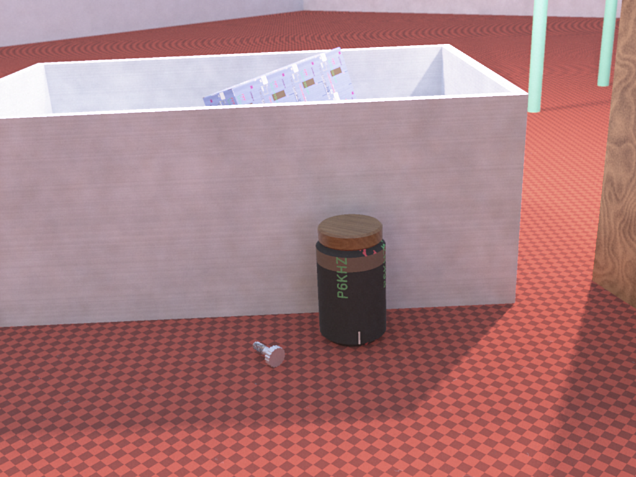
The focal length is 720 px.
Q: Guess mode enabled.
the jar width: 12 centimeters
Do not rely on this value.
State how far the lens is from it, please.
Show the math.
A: Physical span ≈ 6.3 cm
Edge pixels: (317, 280), (385, 279)
Span in the image = sqrt((385 - 317)^2 + (280 - 279)^2) = 68 px
Distance from the camera = focal length * physical span / span in the image = 720 * 6.3 / 68 = 66.7 cm
